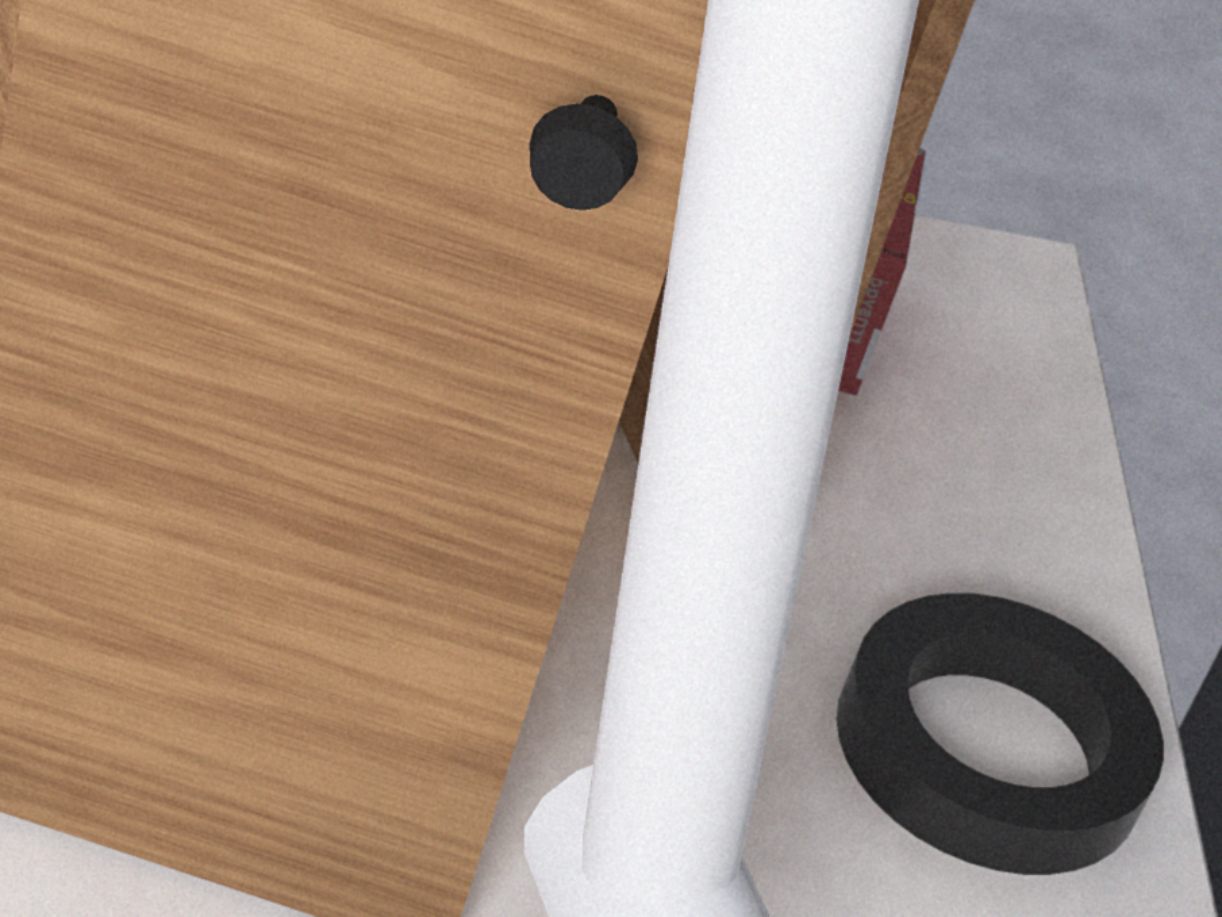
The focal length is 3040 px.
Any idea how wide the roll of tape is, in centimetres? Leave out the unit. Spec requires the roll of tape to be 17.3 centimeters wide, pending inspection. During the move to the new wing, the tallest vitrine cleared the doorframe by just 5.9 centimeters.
11.3
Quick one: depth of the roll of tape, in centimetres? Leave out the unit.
106.1
